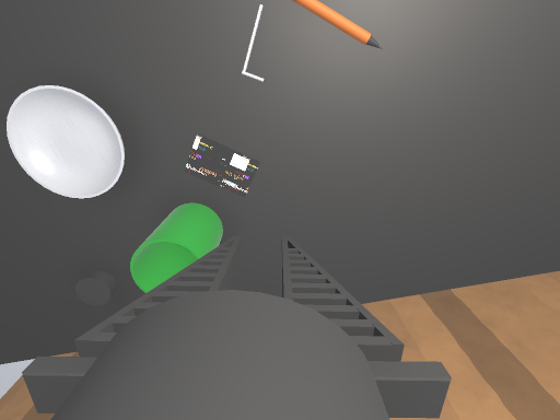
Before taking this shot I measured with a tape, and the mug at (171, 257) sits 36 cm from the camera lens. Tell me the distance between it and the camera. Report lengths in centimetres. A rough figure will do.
36 cm.

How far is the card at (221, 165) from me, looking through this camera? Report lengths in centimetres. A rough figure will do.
35 cm.

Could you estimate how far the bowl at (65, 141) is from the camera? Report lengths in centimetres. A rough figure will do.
33 cm.

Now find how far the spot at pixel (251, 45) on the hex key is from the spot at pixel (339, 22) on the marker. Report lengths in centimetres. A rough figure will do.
10 cm.

